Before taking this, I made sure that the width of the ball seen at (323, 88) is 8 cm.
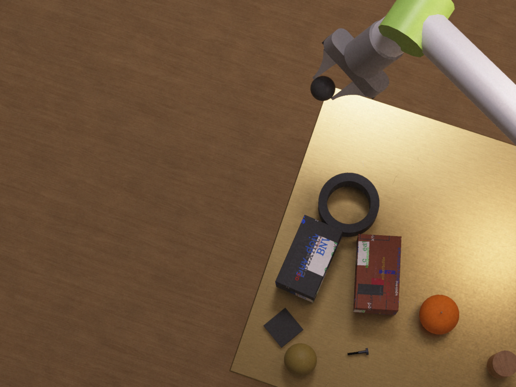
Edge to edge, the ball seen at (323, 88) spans 8 cm.
